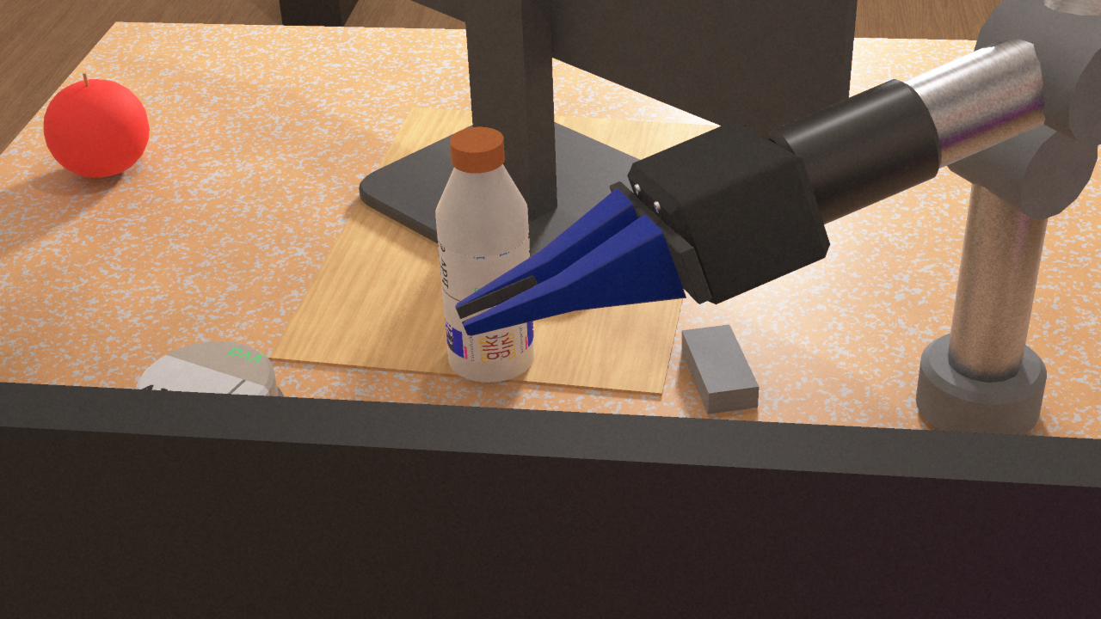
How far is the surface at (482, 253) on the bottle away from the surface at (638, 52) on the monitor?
About 6.8 inches
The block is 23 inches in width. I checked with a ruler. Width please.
23 inches can't be right. It looks like about 1.3 inches.
